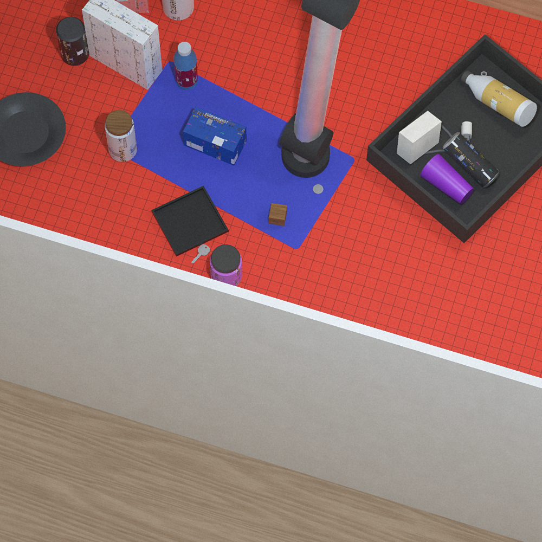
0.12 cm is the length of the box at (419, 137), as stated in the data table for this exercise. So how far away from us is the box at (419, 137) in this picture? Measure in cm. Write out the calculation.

0.12 cm can't be right, so I'll go by the picture.
Actual size ≈ 12.2 cm
Opposite edges: (397, 153), (440, 121)
Size in pixels = sqrt((440 - 397)^2 + (153 - 121)^2) = 54 px
Focal length ≈ 1940 px
Distance = focal length * actual size / size in pixels = 1940 * 12.2 / 54 = 438.3 cm
